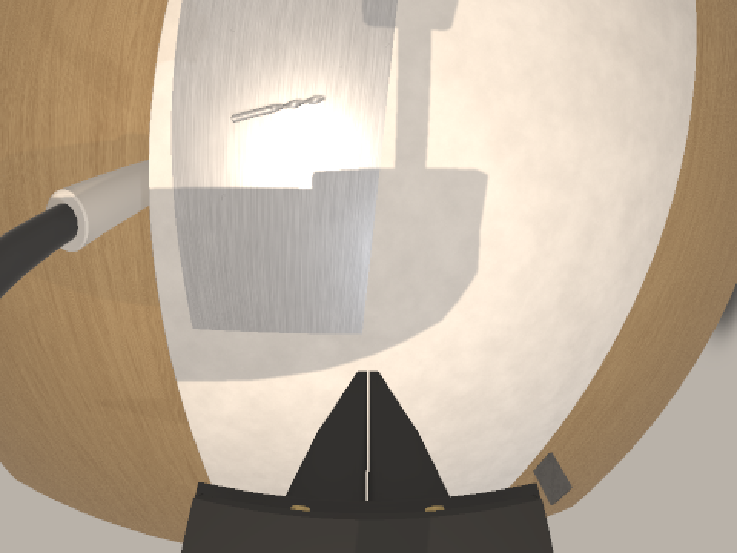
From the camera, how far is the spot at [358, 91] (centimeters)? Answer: 32 centimeters.
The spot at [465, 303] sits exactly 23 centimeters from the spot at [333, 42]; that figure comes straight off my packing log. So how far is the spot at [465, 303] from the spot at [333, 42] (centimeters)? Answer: 23 centimeters.
